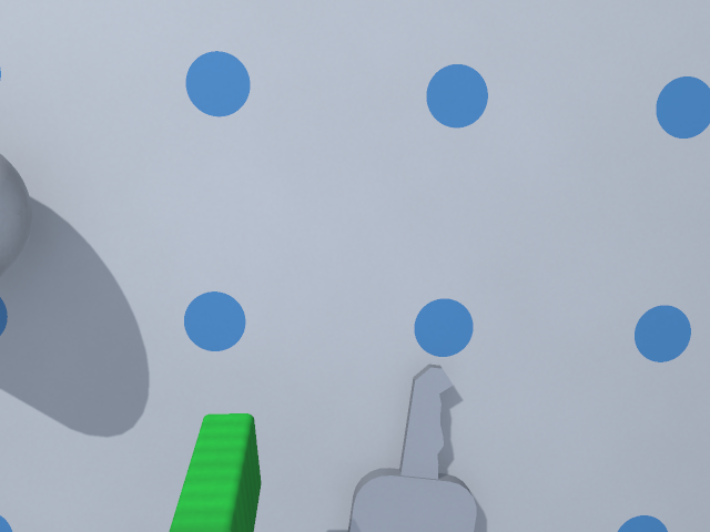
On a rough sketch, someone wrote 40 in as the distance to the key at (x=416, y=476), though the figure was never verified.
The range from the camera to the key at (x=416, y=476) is 5 in.
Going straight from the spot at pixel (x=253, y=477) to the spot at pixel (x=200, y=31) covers 3 in.
